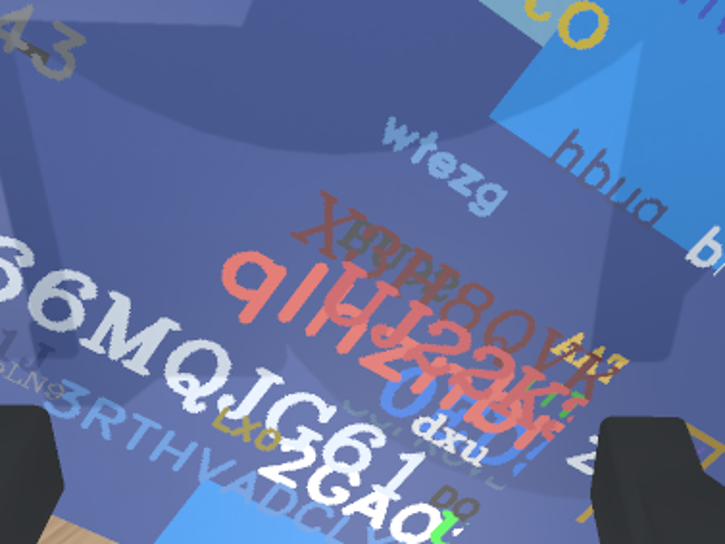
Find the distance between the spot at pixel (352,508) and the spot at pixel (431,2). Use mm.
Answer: About 70 millimetres, straight-line.
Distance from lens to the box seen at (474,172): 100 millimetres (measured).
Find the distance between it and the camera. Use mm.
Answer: The stated value is 100 millimetres.
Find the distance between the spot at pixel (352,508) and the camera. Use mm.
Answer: 127 millimetres.
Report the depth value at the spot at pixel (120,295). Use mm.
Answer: The camera is 111 millimetres from the spot at pixel (120,295).
